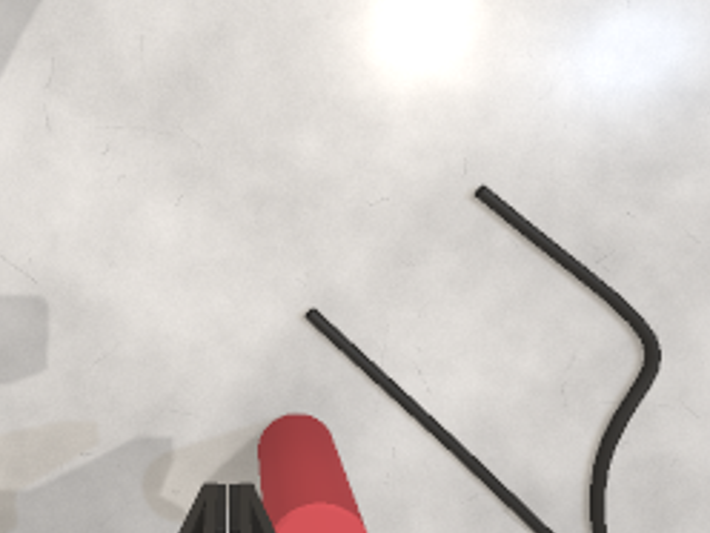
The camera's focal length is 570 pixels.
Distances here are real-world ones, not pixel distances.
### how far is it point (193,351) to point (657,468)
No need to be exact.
~18 cm

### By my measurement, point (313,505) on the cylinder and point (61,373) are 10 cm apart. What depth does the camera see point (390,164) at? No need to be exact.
~20 cm

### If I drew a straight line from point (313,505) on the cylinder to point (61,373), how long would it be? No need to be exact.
10 cm

